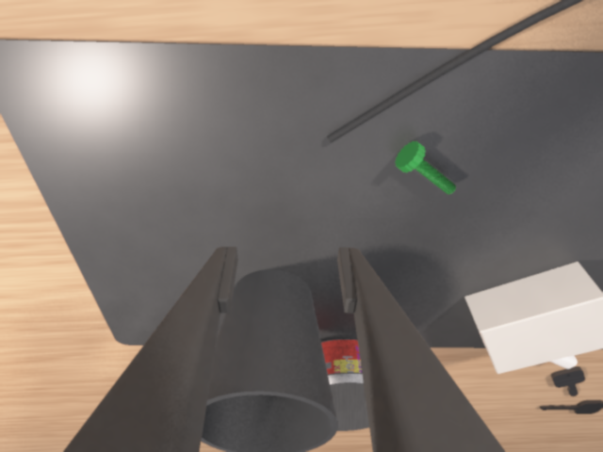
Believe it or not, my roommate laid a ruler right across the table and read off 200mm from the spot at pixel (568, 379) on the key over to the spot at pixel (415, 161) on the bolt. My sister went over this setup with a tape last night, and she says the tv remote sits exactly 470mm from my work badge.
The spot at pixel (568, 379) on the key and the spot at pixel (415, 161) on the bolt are 200mm apart.
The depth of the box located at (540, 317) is 160mm.
